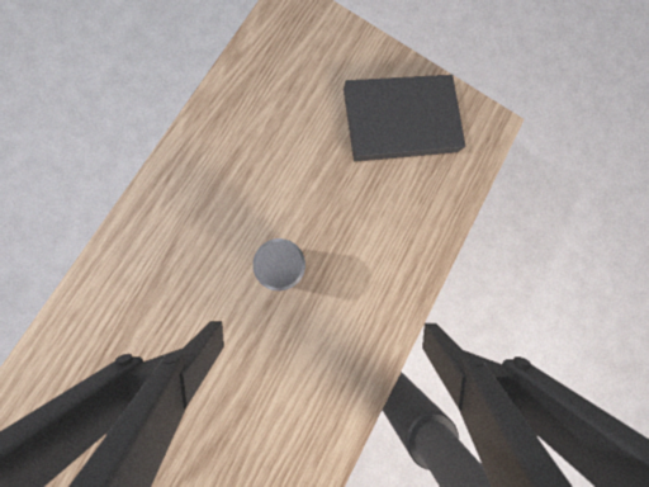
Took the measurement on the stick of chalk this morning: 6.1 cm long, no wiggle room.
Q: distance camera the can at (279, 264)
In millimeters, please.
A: 341 mm.
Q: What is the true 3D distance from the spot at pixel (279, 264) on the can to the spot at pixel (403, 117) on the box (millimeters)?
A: 346 mm.
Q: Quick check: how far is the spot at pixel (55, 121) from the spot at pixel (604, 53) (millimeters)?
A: 2648 mm.
